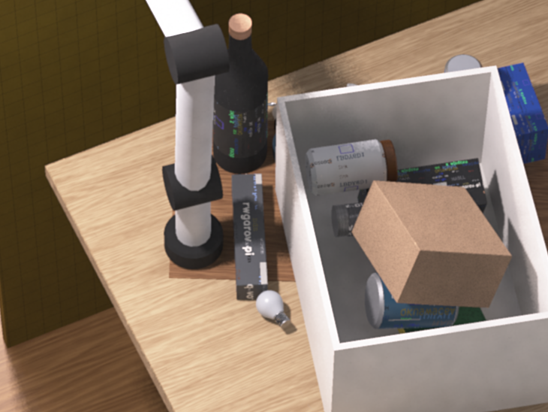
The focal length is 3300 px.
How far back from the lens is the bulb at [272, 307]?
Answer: 445 cm
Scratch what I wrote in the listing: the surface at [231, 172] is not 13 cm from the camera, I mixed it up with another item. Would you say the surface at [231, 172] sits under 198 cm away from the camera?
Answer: no
